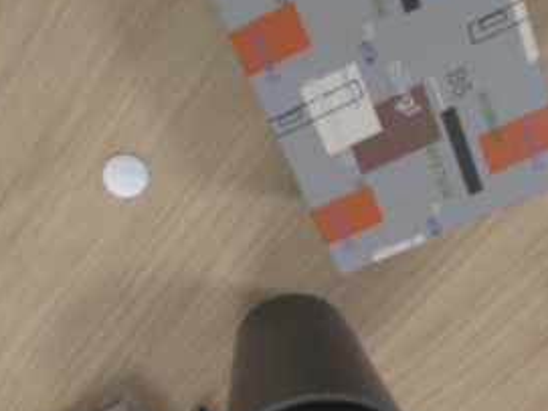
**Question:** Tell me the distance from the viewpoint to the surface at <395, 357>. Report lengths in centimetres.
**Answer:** 41 centimeters

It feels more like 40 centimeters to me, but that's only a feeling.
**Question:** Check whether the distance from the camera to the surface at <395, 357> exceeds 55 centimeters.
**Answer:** no

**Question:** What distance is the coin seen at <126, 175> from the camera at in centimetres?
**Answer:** 35 centimeters

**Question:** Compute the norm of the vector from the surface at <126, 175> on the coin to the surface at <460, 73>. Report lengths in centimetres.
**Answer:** 15 centimeters

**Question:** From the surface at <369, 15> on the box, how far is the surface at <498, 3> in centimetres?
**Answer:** 4 centimeters

